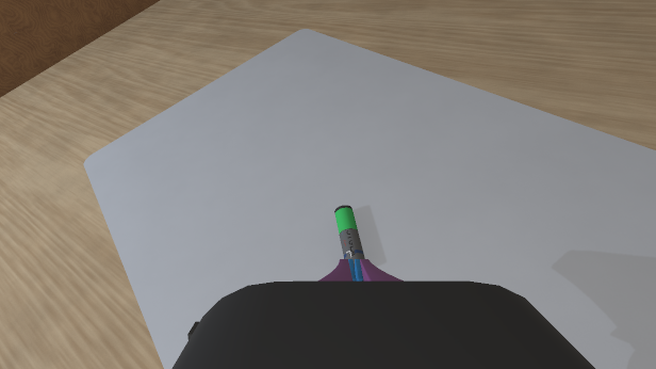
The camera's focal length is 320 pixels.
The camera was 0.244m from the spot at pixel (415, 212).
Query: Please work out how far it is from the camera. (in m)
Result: 0.244m
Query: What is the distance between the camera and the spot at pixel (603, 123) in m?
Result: 0.261m
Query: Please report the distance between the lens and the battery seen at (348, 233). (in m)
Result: 0.228m
